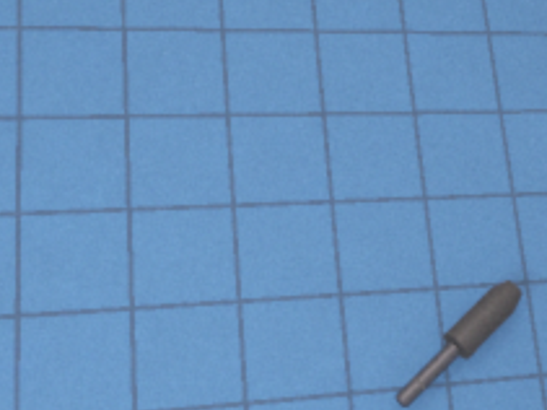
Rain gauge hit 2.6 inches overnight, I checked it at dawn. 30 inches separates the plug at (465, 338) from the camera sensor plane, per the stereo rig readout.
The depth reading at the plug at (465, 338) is 30 inches.
